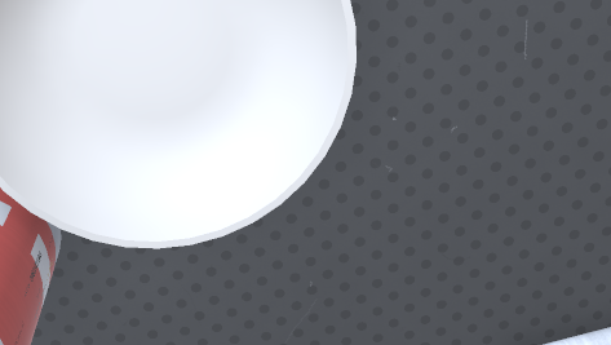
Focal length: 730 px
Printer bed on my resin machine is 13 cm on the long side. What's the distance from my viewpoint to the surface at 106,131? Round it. ~28 cm
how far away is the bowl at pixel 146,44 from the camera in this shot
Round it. ~27 cm
